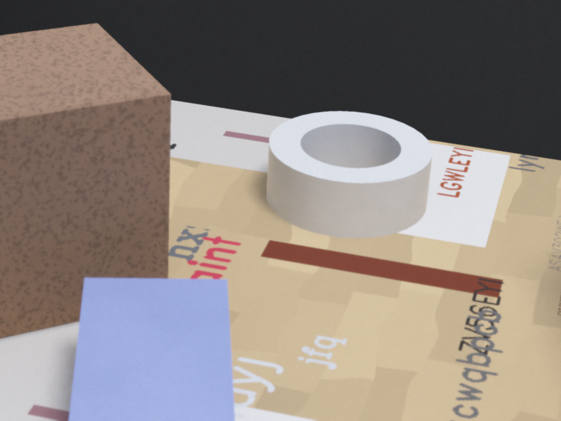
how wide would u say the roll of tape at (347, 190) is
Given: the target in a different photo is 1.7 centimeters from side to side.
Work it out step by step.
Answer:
Distance: about 45.7 cm
Edges: (268, 170), (429, 179)
Span in pixels = sqrt((429 - 268)^2 + (179 - 170)^2) = 161 px
Focal length: about 1470 px
Actual span = distance * span in pixels / focal length = 45.7 * 161 / 1470 = 5.0 cm
